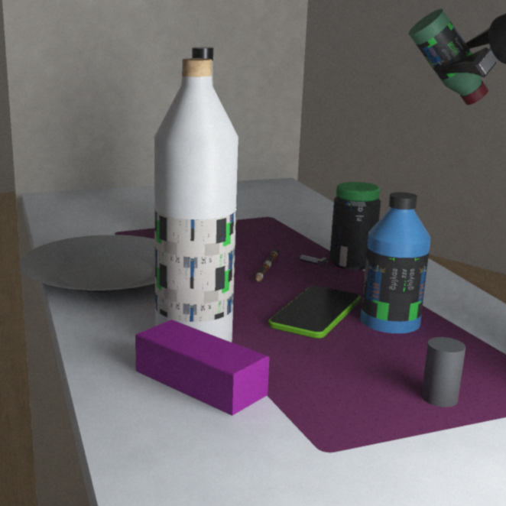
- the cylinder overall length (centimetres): 6.6
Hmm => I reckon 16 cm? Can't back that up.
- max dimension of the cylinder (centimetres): 6.6
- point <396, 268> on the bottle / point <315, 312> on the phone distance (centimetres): 11.5
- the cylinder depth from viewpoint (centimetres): 73.9
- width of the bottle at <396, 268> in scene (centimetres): 6.7
